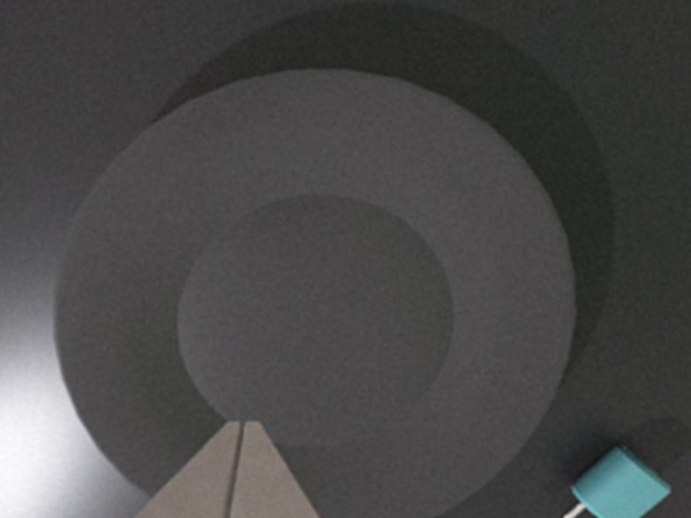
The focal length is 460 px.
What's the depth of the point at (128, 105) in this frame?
20 cm
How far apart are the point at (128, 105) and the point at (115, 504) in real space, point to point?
22.7 cm
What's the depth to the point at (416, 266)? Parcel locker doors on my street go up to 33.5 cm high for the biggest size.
23.7 cm
